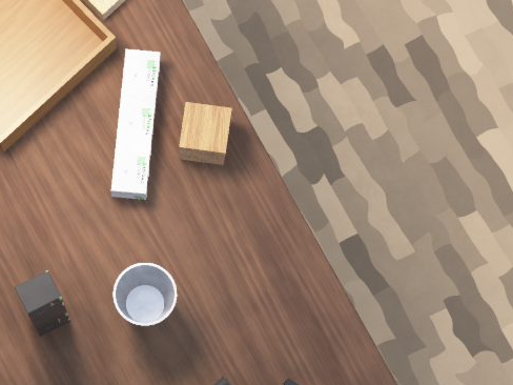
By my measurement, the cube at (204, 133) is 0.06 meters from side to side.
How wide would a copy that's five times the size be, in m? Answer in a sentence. That comes to 0.3 meters.
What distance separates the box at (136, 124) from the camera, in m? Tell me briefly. Depth: 1.93 meters.
